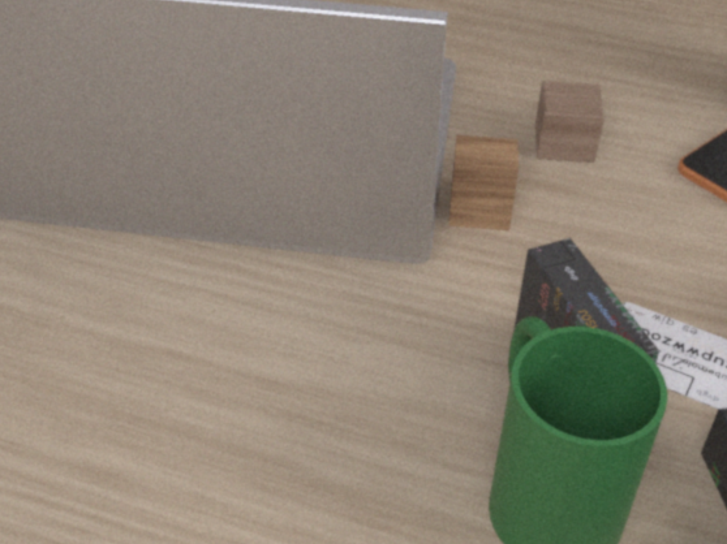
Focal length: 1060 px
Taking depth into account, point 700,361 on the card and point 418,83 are 0.239 meters apart.
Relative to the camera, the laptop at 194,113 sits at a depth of 0.573 meters.
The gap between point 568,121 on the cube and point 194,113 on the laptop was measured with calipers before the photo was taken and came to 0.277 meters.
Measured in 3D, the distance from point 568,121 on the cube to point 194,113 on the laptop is 0.277 meters.
